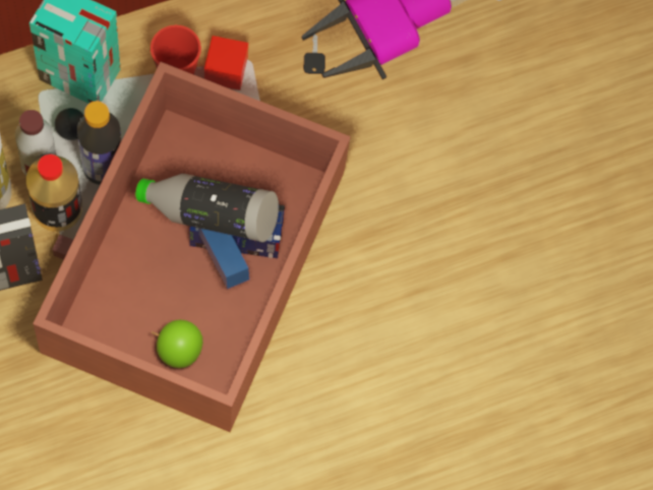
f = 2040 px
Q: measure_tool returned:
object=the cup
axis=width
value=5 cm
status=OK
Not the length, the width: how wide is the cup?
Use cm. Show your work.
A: Physical size: about 5.0 cm (your figure)
No estimate is needed, so the answer is 5.0 cm.
